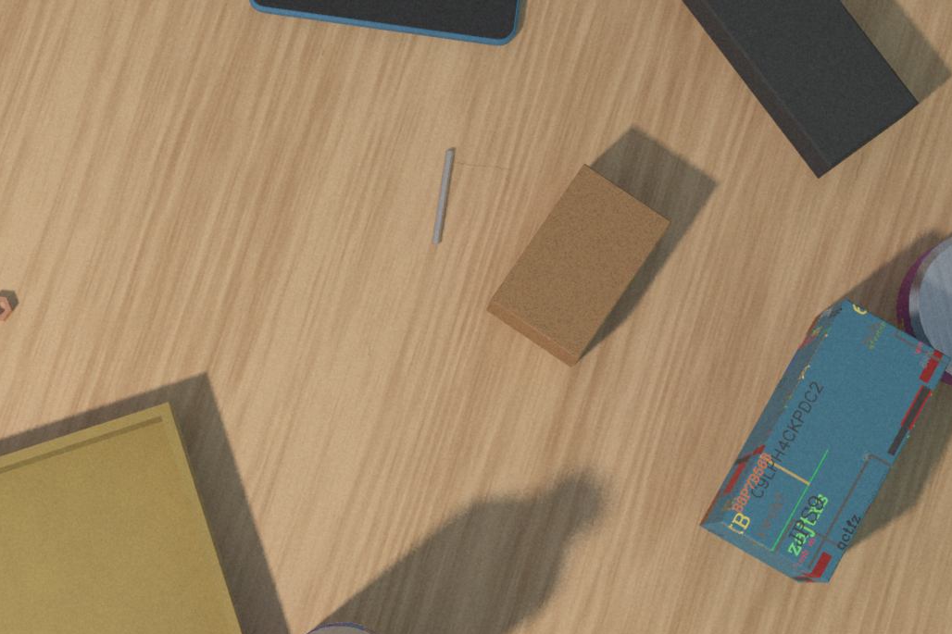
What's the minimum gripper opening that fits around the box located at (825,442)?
Maybe 77 mm.
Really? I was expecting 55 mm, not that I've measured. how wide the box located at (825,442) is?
Looks like 77 mm.
